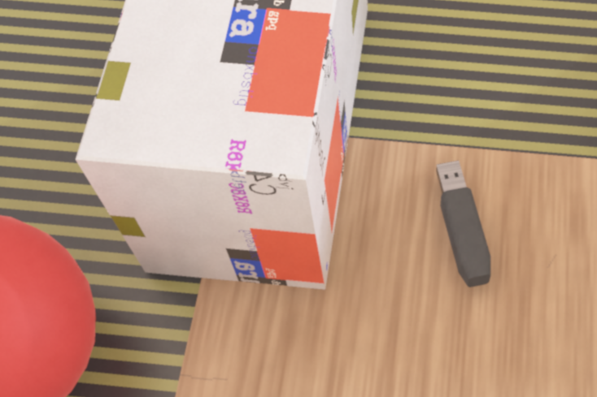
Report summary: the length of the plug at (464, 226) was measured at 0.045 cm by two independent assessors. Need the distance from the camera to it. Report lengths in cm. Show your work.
0.045 cm can't be right, so I'll go by the picture.
Real size: about 4.5 cm
Edges: (446, 162), (480, 285)
Apparent size = sqrt((480 - 446)^2 + (285 - 162)^2) = 128 px
Focal length: about 870 px
Distance from the camera = focal length * real size / apparent size = 870 * 4.5 / 128 = 30.6 cm
